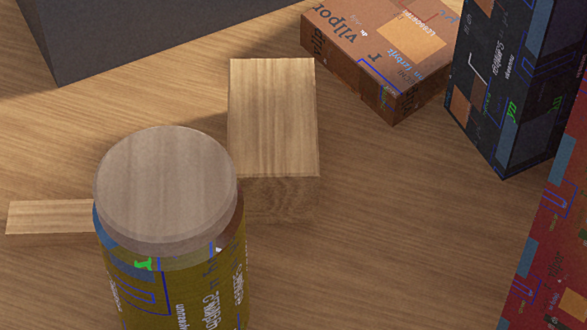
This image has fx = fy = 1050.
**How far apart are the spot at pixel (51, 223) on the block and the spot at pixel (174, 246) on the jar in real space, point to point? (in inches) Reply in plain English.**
In the real scene, the spot at pixel (51, 223) on the block and the spot at pixel (174, 246) on the jar are separated by 6 inches, point to point.

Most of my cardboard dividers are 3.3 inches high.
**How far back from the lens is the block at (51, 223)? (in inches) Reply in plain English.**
Along the camera's viewing axis, the block at (51, 223) is 22.1 inches out.

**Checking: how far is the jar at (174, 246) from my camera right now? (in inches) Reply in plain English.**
The camera is separated from the jar at (174, 246) by 17 inches.

